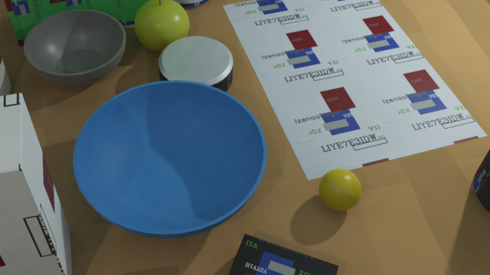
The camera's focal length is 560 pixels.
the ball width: 3.8 cm
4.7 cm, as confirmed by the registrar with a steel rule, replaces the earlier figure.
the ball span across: 4.7 cm
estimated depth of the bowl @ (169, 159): 71.4 cm
